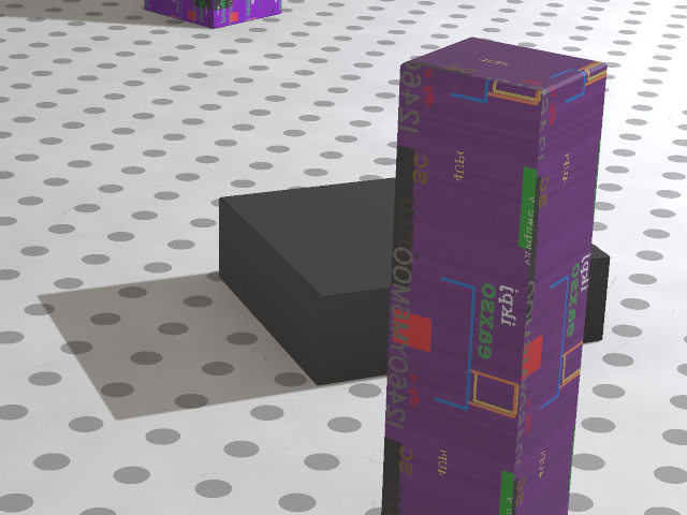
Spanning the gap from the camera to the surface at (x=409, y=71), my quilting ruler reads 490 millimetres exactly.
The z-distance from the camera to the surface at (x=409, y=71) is 490 millimetres.
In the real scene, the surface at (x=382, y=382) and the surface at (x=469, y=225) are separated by 302 millimetres, point to point.
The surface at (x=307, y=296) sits 778 millimetres from the camera.
